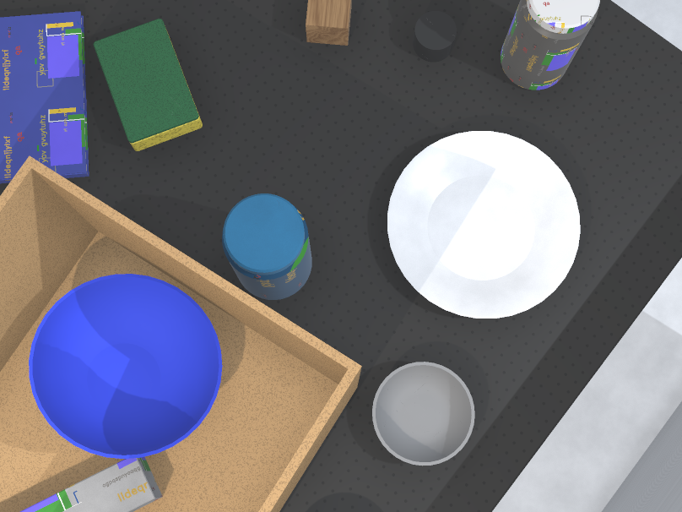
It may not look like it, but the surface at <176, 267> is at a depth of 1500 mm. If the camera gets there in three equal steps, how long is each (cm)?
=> 50 cm
